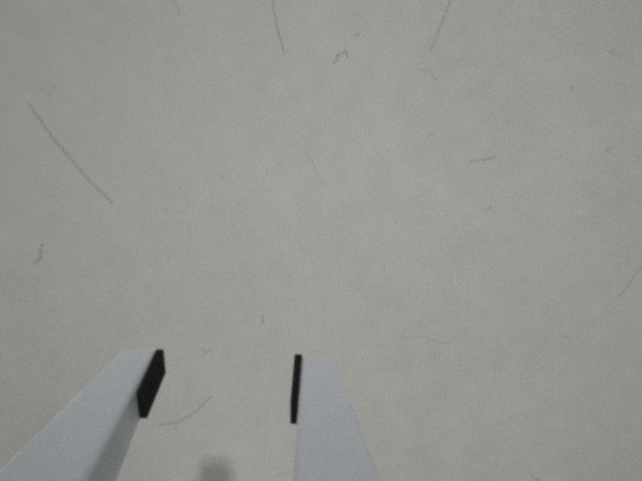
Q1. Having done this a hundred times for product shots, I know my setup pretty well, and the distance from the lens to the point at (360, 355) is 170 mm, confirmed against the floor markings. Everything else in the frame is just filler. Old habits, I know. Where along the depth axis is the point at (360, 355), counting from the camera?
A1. 170 mm.

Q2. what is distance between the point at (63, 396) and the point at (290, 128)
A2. 94 mm.

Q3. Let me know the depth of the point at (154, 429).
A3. 157 mm.

